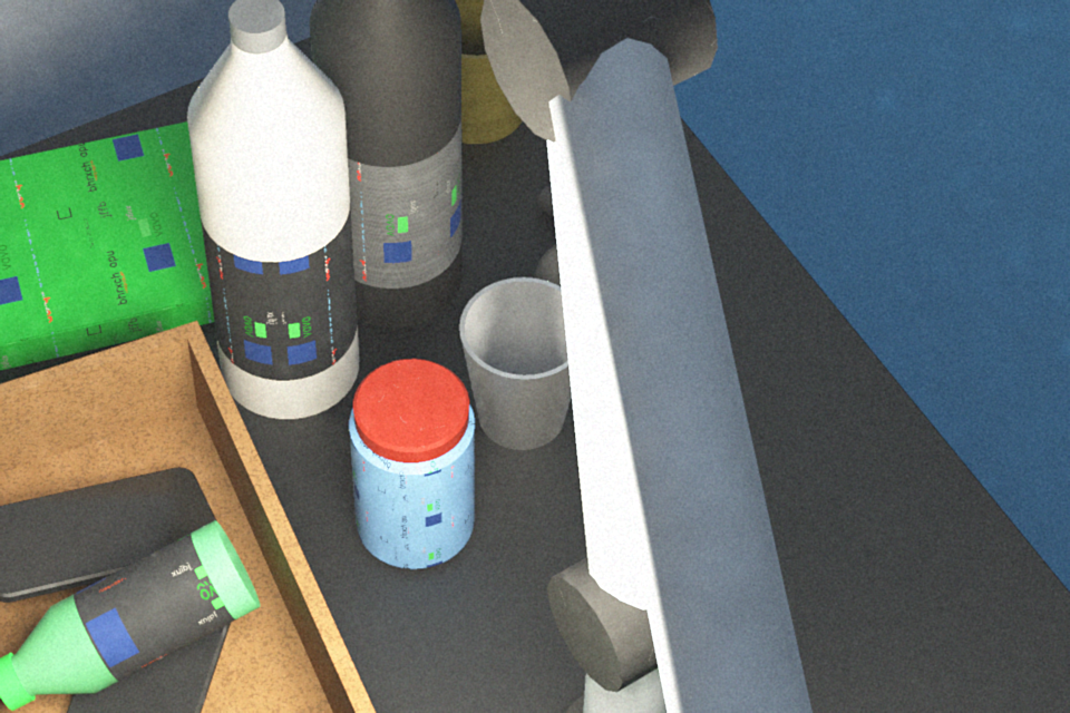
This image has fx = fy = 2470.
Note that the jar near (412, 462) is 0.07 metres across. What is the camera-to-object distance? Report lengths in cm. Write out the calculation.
Actual size ~ 7.0 cm (as stated)
Edges: (352, 463), (473, 463)
Apparent size = 473 - 352 = 121 px
Depth = focal length * actual size / apparent size = 2470 * 7.0 / 121 = 142.9 cm
